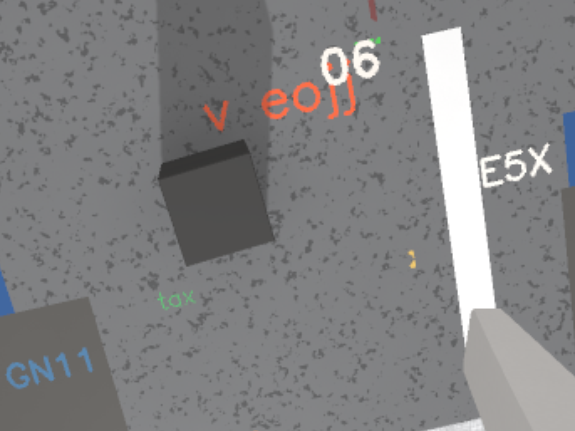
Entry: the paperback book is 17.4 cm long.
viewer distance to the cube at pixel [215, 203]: 32.8 cm.
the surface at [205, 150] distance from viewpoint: 36.5 cm.
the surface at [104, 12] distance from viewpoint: 34.4 cm.
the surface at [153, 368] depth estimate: 38.9 cm.
